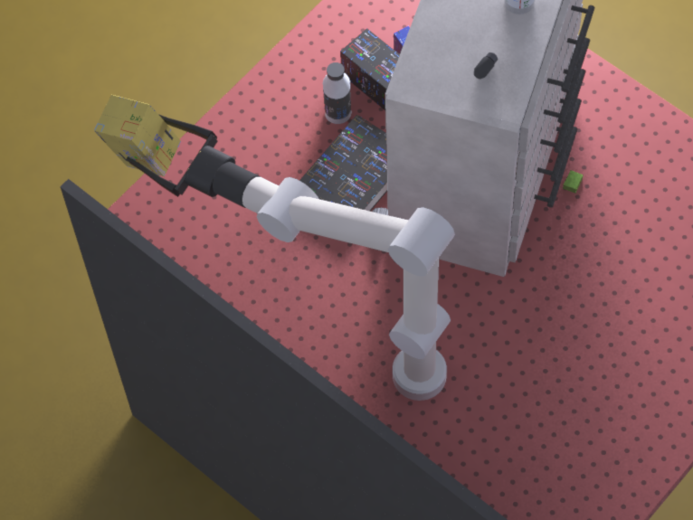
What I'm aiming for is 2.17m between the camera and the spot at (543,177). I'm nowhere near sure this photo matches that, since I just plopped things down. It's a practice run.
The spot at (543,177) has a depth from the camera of 3.47m.
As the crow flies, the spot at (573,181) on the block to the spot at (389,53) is 0.39m.
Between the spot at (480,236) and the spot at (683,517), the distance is 1.02m.
